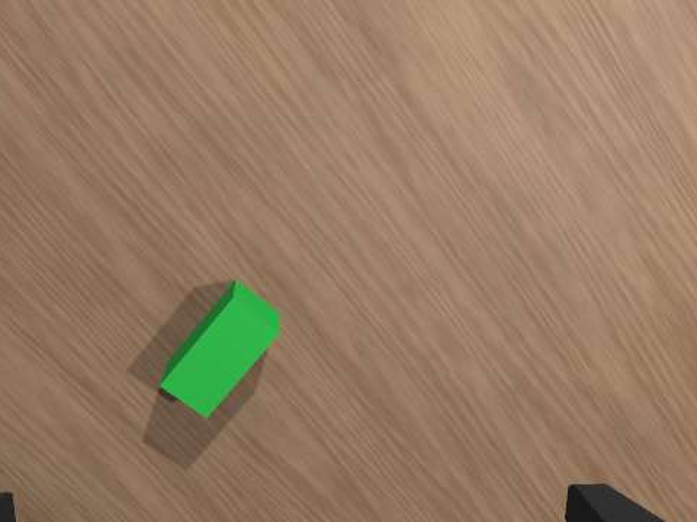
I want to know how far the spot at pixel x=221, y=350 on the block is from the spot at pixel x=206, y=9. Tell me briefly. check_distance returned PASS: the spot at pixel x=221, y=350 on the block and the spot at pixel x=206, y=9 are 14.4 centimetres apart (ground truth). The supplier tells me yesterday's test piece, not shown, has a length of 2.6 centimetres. I get 14.4 centimetres.
